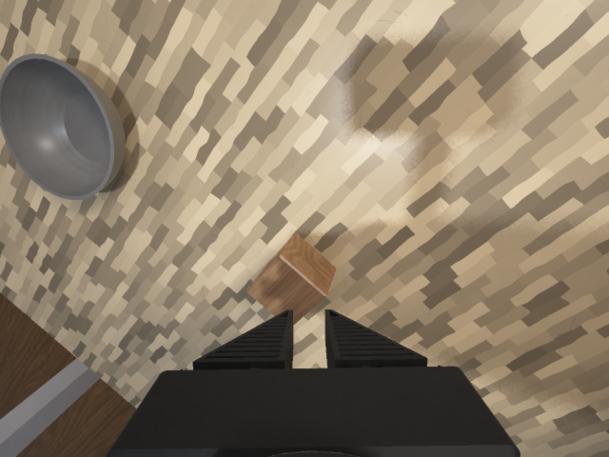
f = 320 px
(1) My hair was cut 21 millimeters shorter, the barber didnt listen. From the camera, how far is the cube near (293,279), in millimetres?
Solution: Roughly 219 millimeters from the viewpoint.
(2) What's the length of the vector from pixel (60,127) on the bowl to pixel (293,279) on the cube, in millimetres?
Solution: About 232 millimeters, straight-line.
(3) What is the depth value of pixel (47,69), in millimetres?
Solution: The camera is 234 millimeters from pixel (47,69).
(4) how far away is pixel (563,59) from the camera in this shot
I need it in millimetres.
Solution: I'd say 177 millimeters.
